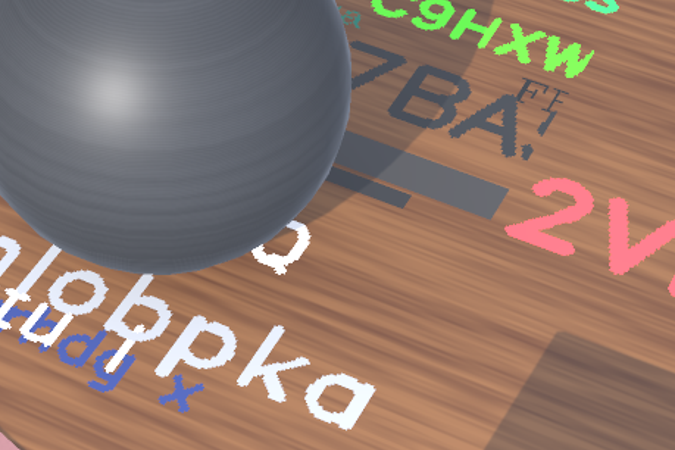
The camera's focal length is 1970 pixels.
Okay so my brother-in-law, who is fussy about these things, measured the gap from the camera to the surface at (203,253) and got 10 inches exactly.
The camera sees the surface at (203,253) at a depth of 10 inches.
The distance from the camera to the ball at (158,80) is 9.4 inches.
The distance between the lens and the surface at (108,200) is 9.6 inches.
